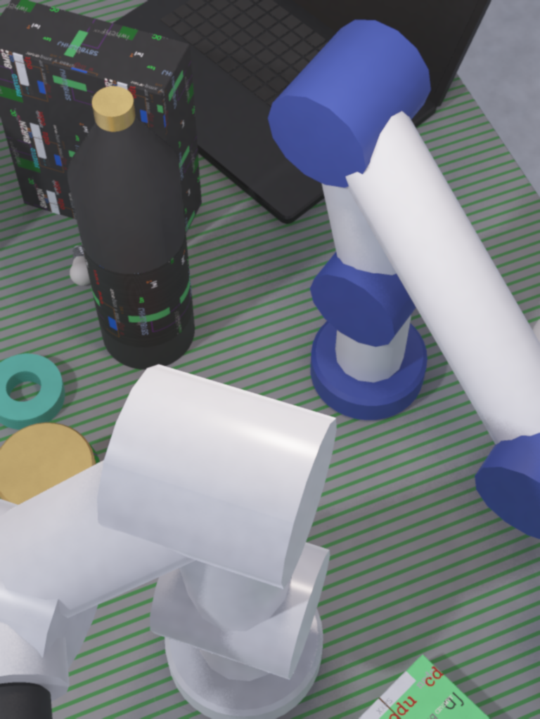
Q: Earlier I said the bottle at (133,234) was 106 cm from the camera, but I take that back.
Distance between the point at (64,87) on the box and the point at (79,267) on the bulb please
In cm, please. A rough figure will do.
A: approx. 18 cm
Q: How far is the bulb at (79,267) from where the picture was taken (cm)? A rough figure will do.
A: approx. 116 cm
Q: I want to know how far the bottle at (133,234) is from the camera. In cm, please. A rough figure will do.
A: approx. 96 cm
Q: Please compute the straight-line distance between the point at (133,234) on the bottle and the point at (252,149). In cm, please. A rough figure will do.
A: approx. 33 cm
